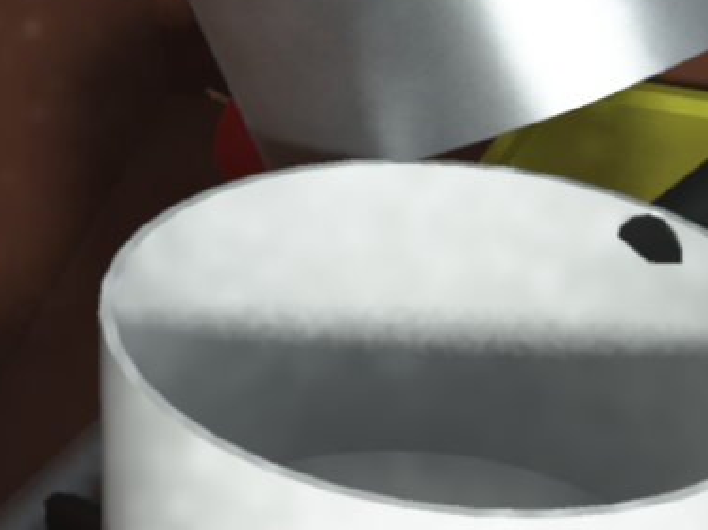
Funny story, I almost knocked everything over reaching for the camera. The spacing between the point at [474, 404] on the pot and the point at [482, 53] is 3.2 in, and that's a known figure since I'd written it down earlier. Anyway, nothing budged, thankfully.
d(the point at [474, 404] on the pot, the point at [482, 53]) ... 3.2 in
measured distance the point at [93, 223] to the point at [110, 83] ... 1.9 in
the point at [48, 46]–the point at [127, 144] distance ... 3.3 in
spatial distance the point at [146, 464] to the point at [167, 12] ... 16.5 in
